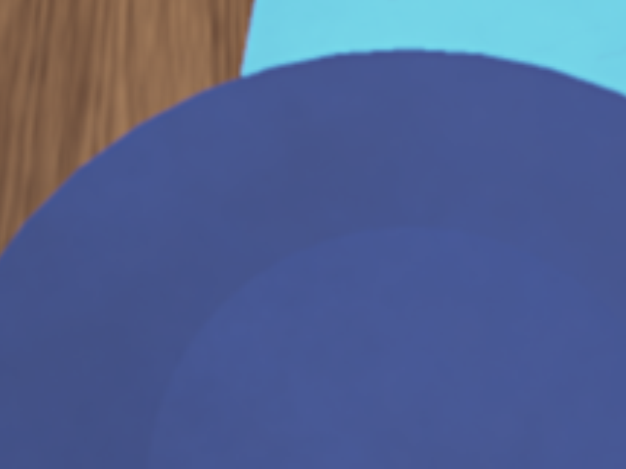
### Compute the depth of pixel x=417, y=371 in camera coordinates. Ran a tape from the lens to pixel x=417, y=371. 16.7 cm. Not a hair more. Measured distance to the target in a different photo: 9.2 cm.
16.7 cm

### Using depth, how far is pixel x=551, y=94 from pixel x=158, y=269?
8.8 cm

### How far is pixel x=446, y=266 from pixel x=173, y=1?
9.8 cm

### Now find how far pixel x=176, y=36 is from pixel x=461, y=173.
7.8 cm

